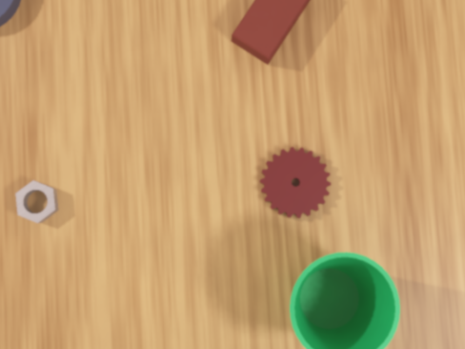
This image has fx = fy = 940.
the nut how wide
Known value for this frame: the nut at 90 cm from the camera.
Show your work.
Depth = 90.0 cm (from the question)
Edges: (16, 193), (57, 210)
Size in pixels = sqrt((57 - 16)^2 + (210 - 193)^2) = 44 px
Actual size = depth * size in pixels / focal length = 90.0 * 44 / 940 = 4.2 cm
